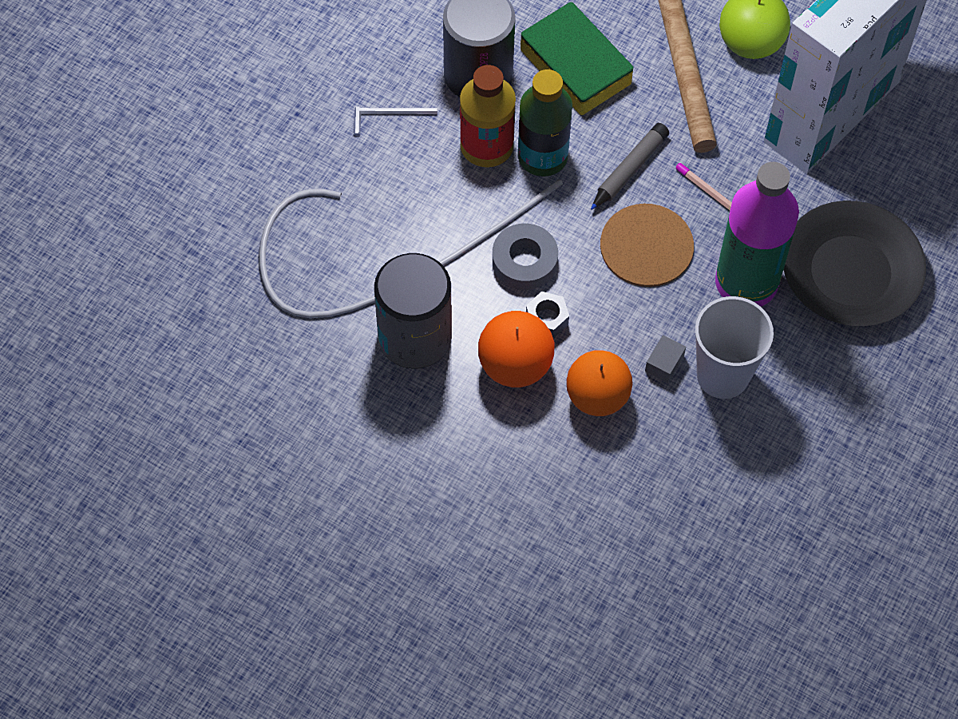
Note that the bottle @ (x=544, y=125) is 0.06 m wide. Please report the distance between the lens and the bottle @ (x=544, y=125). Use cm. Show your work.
True size = 6.0 cm (from the question)
Edge pixels: (518, 121), (570, 124)
Size in pixels = √((570 - 518)² + (124 - 121)²) = 52 px
Focal length ≈ 2050 px
Depth = focal length · true size / size in pixels = 2050 · 6.0 / 52 = 236.5 cm
